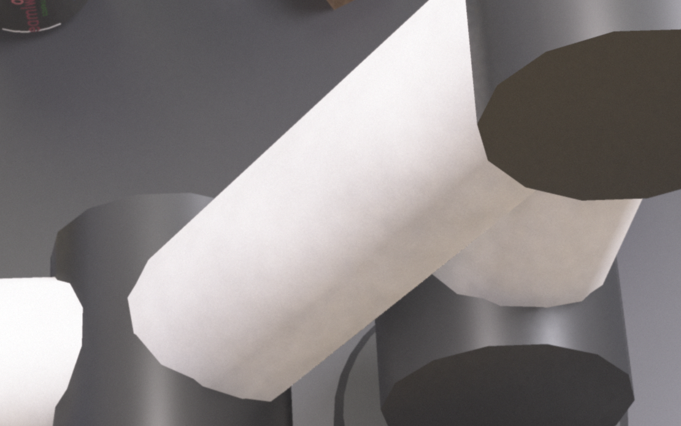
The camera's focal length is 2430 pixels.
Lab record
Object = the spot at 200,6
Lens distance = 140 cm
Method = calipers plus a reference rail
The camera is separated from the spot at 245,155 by 134.6 cm.
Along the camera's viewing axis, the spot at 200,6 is 140 cm out.
